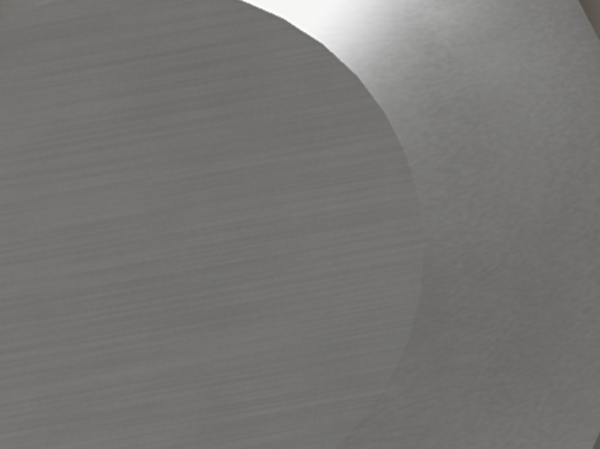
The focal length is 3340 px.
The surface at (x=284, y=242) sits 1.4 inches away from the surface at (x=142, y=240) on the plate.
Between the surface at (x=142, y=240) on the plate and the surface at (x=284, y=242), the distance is 1.4 inches.
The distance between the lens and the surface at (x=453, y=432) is 32.2 inches.
